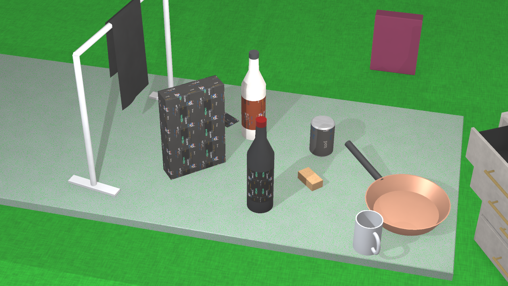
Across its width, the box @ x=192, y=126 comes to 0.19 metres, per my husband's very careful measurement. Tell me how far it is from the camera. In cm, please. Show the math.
Actual size = 19.0 cm (your figure)
Edges: (160, 129), (225, 125)
Size in the image = √((225 − 160)² + (129 − 125)²) = 65 px
Focal length ≈ 850 px
Depth = focal length × actual size ÷ size in the image = 850 × 19.0 ÷ 65 = 248.5 cm
